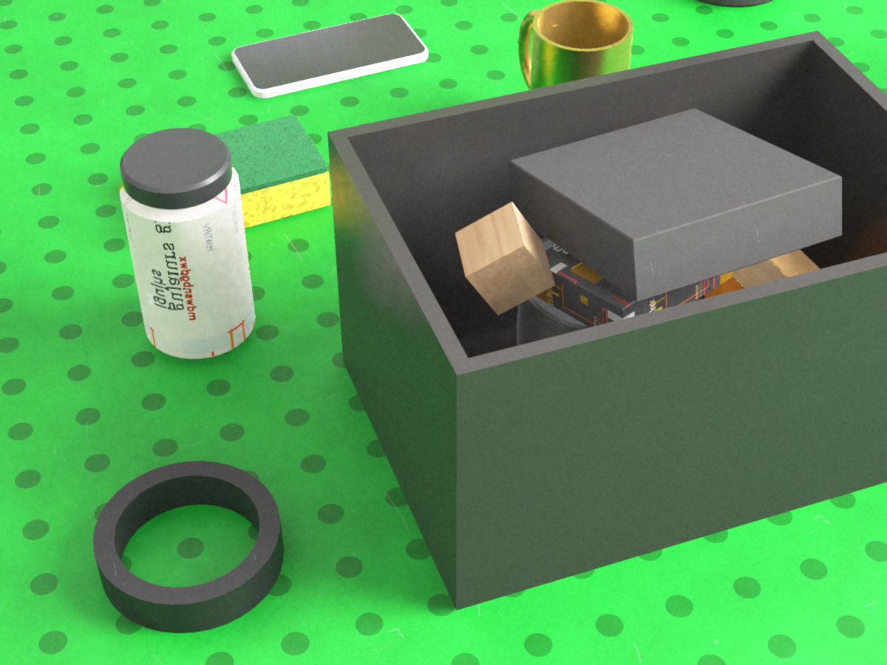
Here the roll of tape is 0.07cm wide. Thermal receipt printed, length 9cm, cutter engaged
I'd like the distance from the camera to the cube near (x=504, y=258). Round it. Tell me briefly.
Looks like 74cm.
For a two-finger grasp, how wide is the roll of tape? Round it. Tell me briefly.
That 0.07cm doesn't fit this picture. I'd estimate 10cm.
